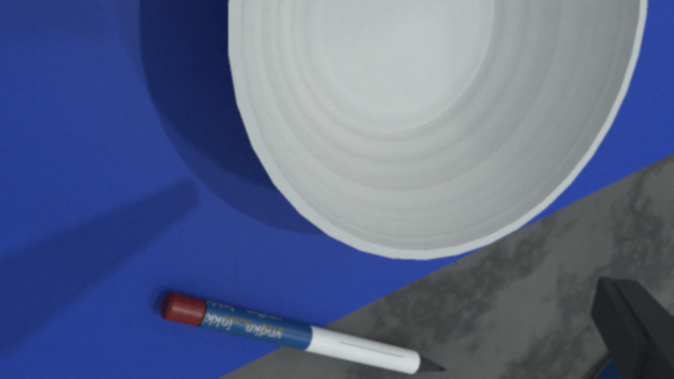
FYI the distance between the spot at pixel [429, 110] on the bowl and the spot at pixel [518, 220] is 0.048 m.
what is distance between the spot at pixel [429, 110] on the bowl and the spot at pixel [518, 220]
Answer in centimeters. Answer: 4.8 cm
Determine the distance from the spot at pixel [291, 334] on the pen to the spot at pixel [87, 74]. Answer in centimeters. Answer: Approx. 10.6 cm
